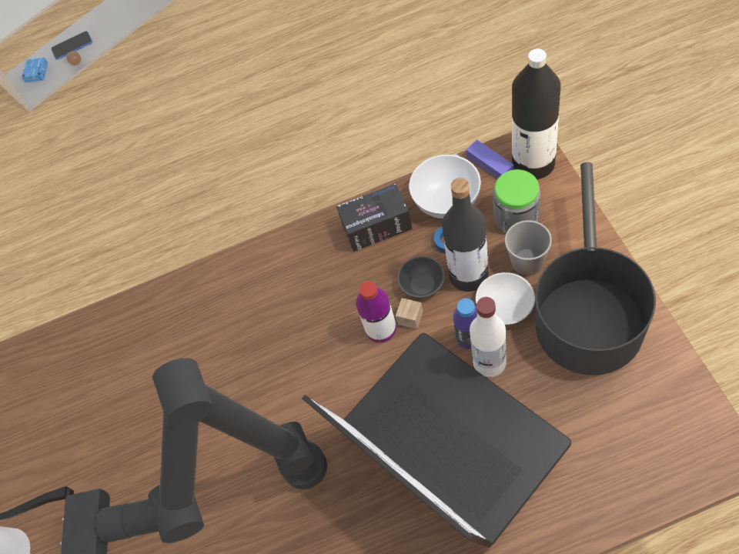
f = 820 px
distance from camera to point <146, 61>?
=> 2877 mm
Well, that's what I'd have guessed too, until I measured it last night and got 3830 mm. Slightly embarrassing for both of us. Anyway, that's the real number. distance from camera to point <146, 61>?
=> 3830 mm
